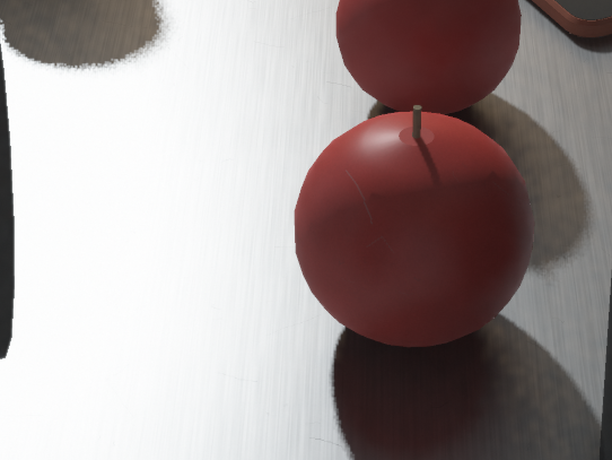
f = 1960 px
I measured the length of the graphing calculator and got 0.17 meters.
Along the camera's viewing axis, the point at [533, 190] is 0.678 meters out.
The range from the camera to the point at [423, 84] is 0.685 meters.
